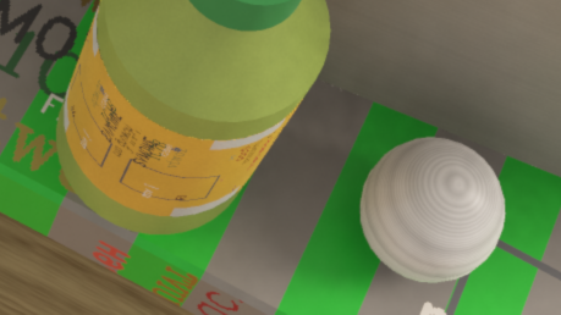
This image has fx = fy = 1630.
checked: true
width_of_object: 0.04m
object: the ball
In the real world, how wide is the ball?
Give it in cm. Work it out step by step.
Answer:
True span ≈ 4.0 cm, as given
No estimate is needed, so the answer is 4.0 cm.
